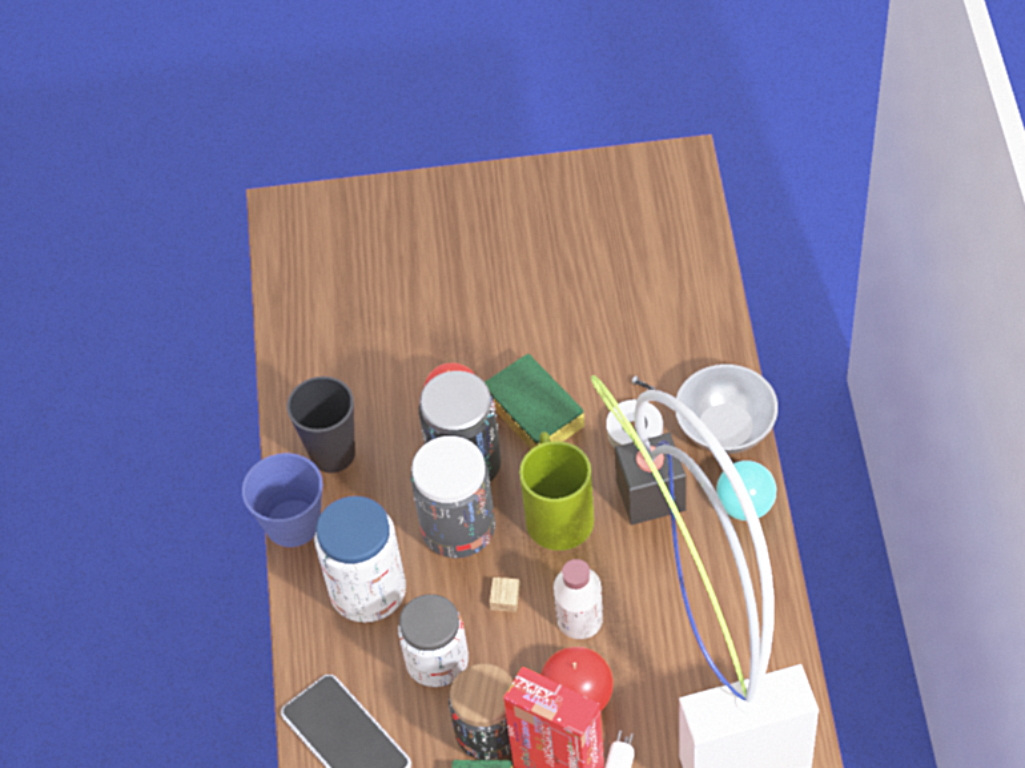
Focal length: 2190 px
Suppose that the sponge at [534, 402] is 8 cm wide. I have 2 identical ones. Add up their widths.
Going by the figure you gave, it's 16 cm.
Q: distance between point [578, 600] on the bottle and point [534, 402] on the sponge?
30 cm
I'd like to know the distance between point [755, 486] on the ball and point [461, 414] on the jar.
I get 35 cm.
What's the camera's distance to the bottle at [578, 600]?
241 cm.
